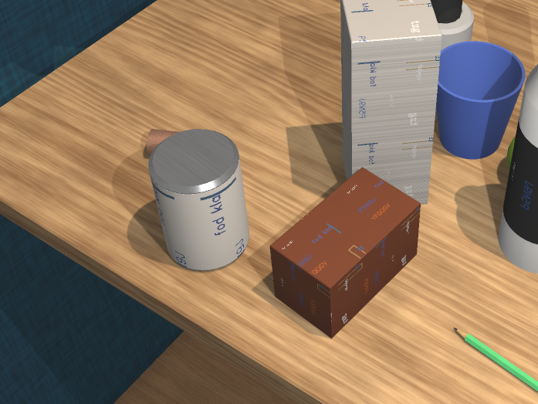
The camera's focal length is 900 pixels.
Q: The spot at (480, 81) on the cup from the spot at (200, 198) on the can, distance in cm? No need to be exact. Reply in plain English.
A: The distance is about 33 centimeters.
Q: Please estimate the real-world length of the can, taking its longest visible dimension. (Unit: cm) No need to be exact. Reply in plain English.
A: I'd say 12 centimeters.
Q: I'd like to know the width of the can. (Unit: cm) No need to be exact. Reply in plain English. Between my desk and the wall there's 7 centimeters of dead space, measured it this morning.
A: 7 centimeters or so.
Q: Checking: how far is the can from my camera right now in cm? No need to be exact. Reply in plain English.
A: About 72 centimeters from the camera.
